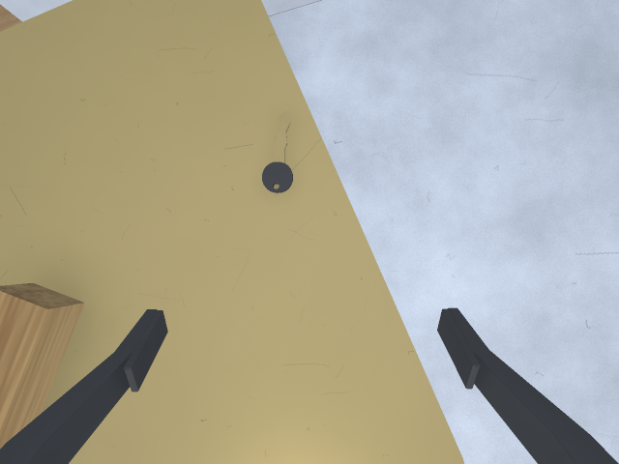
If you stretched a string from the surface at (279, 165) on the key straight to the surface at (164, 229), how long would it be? 0.084 metres
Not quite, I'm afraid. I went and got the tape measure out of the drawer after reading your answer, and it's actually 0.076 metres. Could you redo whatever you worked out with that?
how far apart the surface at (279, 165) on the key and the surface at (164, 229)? 0.076 metres
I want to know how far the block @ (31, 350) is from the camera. 0.167 metres
